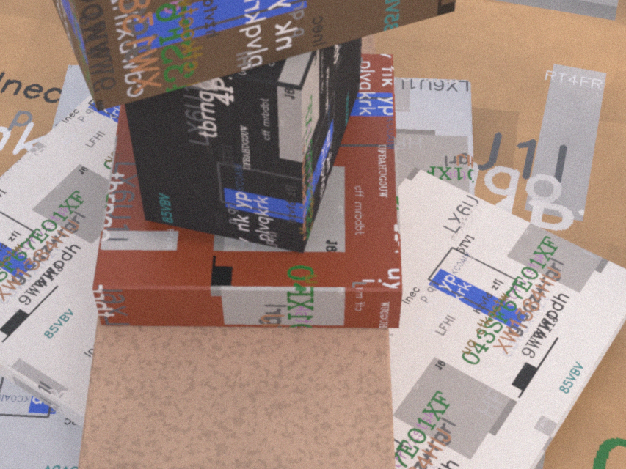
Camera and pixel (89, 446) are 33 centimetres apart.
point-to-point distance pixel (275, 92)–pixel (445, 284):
15 centimetres
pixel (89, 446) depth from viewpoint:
33 centimetres
